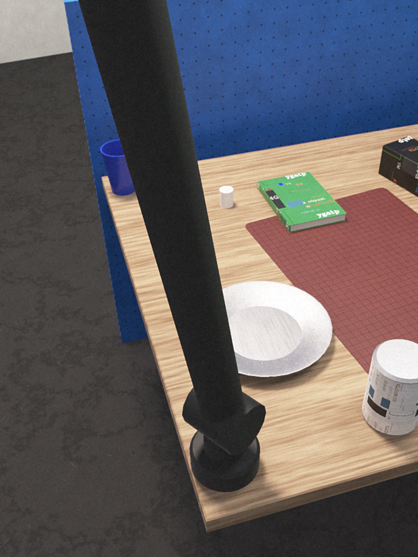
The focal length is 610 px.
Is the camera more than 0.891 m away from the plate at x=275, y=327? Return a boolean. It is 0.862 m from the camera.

False

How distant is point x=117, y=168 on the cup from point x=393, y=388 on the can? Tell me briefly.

0.657 m

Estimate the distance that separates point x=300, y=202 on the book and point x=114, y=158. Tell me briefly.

I get 0.343 m.

